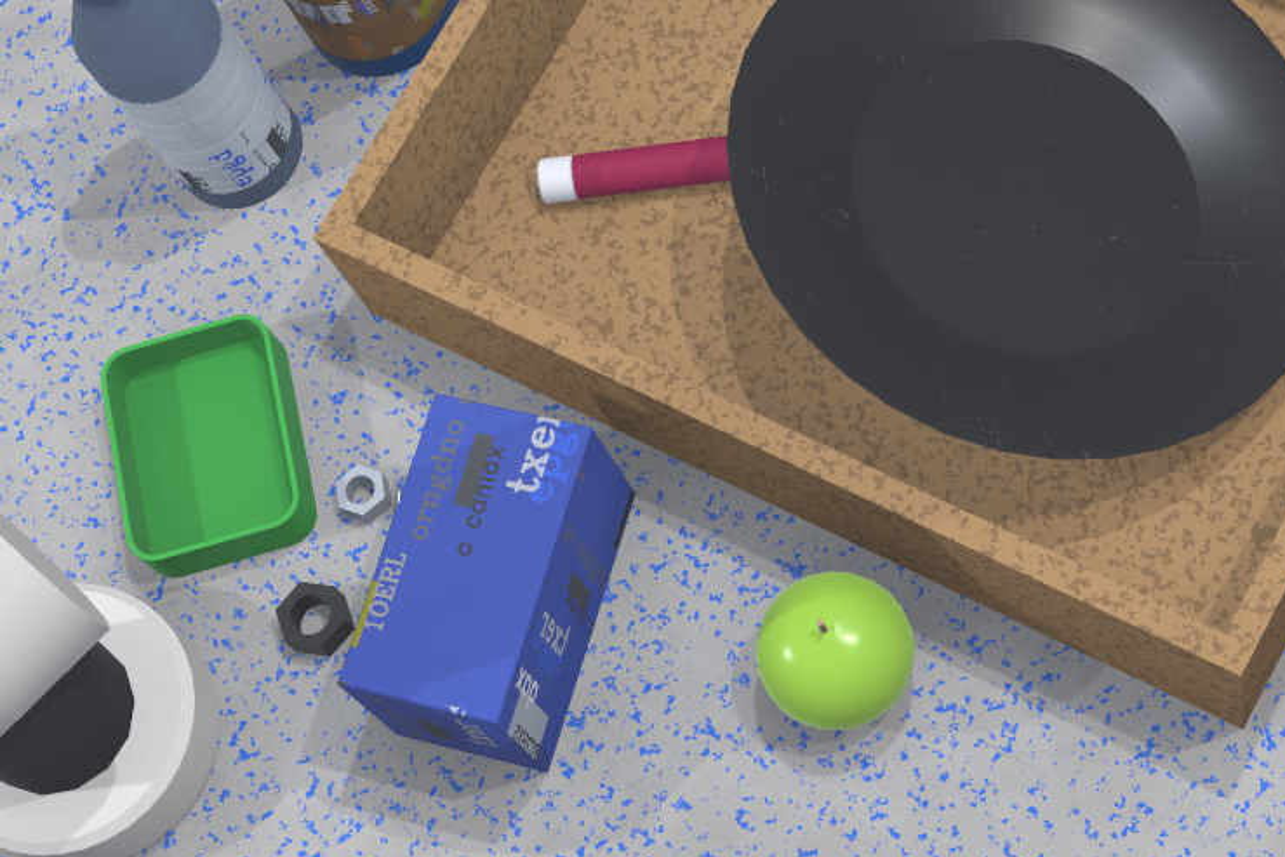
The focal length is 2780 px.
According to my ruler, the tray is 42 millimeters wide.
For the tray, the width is 42 millimeters.
